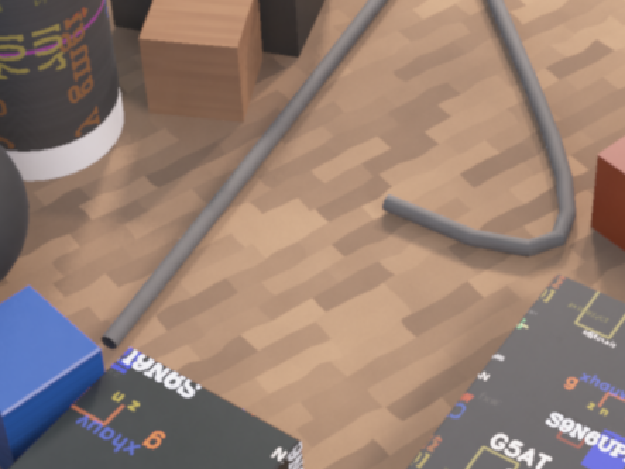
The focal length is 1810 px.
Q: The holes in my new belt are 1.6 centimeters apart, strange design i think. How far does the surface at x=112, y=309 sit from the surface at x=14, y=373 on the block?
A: 7.4 centimeters
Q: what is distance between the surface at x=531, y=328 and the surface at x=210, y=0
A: 19.1 centimeters
